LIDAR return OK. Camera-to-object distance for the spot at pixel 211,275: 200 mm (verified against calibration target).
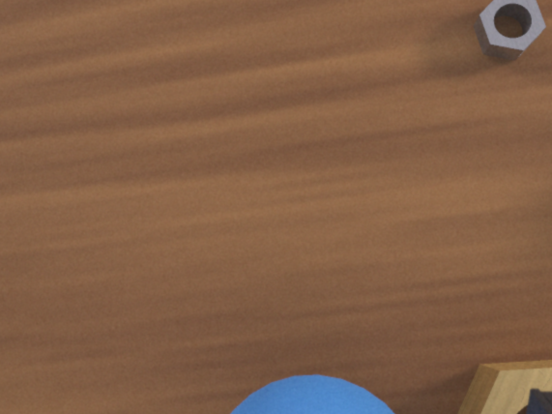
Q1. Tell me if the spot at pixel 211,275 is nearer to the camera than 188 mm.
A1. no

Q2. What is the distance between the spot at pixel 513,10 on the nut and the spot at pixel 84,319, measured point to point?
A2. approx. 155 mm

